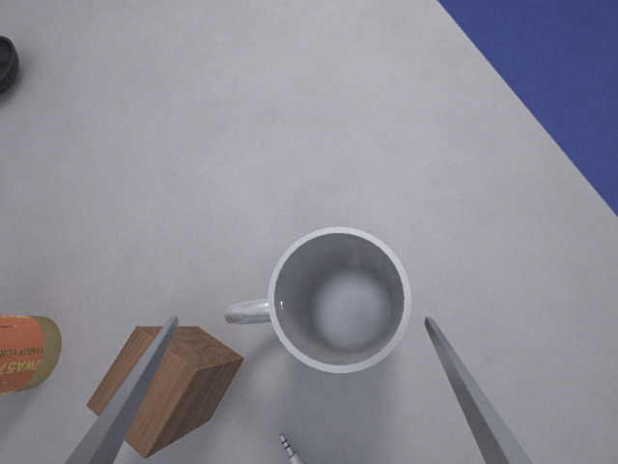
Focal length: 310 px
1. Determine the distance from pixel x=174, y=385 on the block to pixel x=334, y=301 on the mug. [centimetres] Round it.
11 cm.
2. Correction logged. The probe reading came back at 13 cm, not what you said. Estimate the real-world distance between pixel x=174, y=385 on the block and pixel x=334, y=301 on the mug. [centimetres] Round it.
13 cm.
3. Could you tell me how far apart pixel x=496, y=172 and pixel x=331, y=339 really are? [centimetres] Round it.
20 cm.
